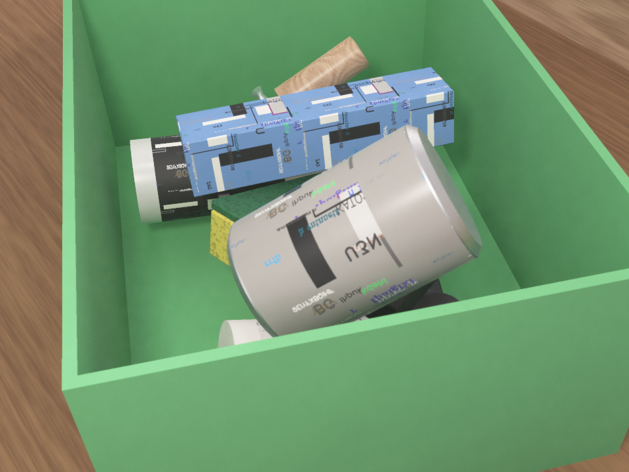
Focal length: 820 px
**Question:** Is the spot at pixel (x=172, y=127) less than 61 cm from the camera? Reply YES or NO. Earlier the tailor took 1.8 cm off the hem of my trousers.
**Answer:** NO

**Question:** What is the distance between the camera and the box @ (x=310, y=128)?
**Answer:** About 54.3 cm

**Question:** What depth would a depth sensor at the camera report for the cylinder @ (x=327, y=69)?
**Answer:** About 60.6 cm

